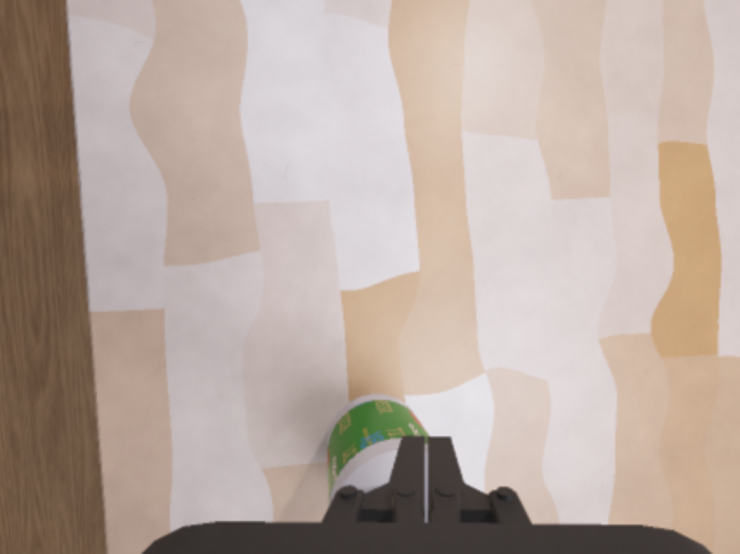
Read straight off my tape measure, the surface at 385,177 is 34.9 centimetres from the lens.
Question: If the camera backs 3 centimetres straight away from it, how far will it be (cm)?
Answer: 37.9 centimetres

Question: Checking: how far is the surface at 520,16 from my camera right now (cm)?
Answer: 36.2 centimetres

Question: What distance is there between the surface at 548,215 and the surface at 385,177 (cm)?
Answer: 14.7 centimetres

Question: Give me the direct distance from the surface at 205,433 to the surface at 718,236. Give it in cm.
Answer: 49.1 centimetres

